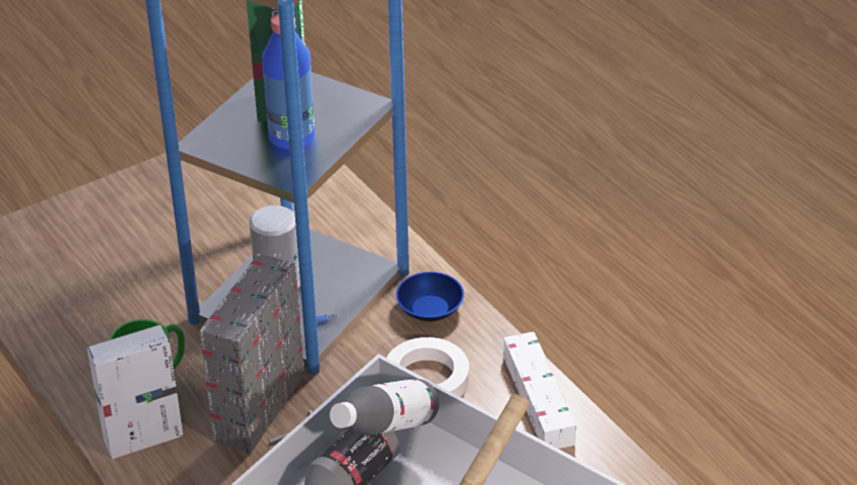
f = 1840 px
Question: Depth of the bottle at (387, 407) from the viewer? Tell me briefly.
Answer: The camera is 7.5 ft from the bottle at (387, 407).

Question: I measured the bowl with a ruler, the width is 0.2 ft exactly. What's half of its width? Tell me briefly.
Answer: That would be 0.1 ft.

